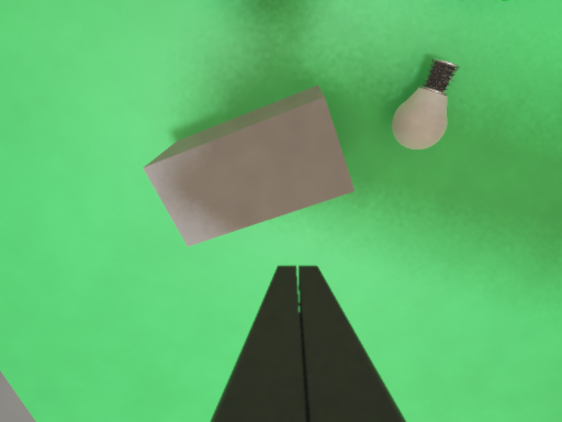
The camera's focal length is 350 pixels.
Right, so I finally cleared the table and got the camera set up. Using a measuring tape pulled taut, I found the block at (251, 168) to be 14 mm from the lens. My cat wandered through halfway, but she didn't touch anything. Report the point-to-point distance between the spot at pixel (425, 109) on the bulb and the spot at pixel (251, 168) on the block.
7.5 cm.
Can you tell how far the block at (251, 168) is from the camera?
Roughly 13.5 cm. The 14 mm figure must have the wrong number or unit.
